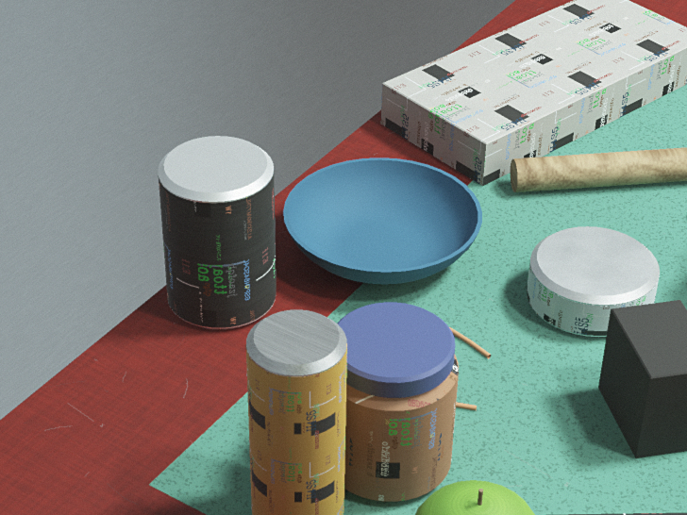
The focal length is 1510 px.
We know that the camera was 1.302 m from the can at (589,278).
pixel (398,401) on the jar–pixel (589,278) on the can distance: 0.289 m
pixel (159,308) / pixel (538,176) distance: 0.393 m
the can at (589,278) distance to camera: 1.302 m
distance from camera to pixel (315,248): 1.388 m
